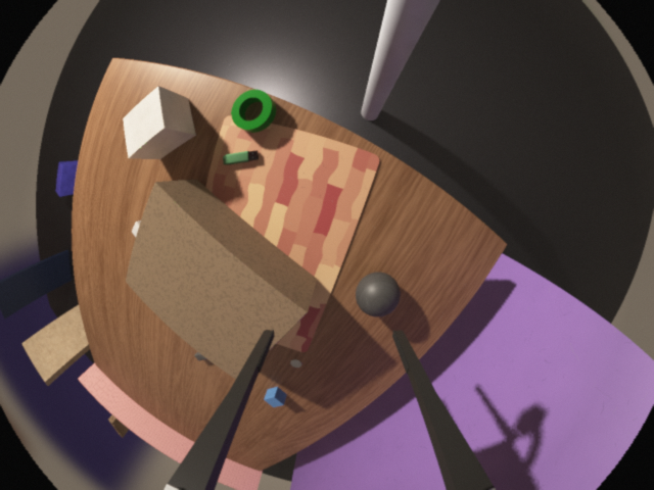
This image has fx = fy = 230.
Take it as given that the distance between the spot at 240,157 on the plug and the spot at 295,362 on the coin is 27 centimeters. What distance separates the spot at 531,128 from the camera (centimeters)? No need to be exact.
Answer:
73
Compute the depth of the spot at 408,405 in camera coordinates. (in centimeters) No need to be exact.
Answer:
37
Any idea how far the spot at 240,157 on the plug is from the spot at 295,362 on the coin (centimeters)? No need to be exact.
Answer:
27
